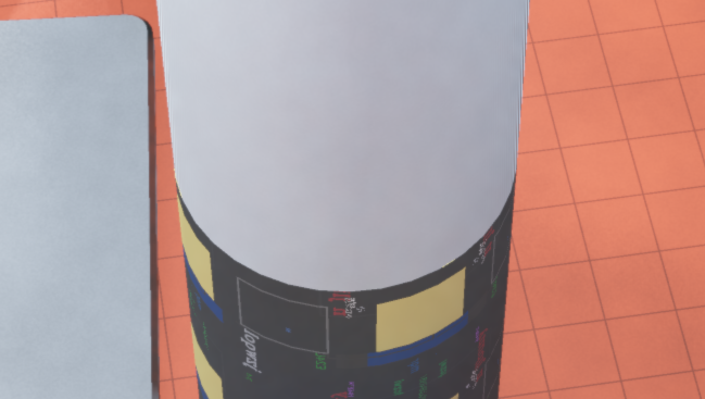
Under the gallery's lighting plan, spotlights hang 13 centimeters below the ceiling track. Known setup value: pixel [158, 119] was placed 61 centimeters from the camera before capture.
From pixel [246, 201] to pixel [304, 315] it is 3.2 centimeters.
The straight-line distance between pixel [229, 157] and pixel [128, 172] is 17 centimeters.
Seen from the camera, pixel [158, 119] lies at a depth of 61 centimeters.
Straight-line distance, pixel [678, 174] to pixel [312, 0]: 22.7 centimeters.
